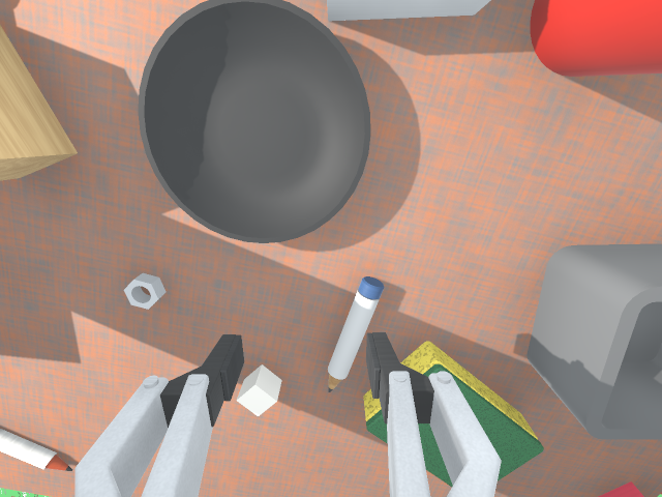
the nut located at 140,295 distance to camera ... 0.21 metres
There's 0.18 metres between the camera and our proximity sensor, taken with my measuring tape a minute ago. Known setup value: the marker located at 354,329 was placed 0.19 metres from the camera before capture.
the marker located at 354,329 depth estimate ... 0.19 metres
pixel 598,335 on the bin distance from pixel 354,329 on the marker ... 0.12 metres
